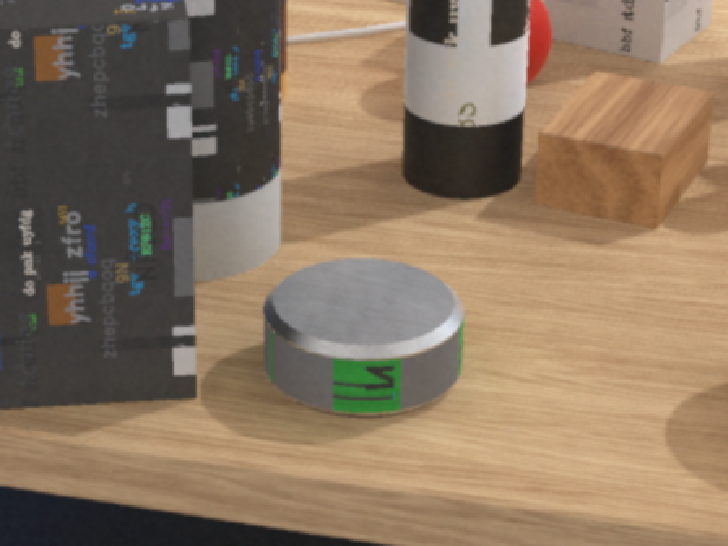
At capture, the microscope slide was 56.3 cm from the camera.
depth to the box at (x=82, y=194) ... 93.3 cm
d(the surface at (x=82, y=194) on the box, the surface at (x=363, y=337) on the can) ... 13.1 cm
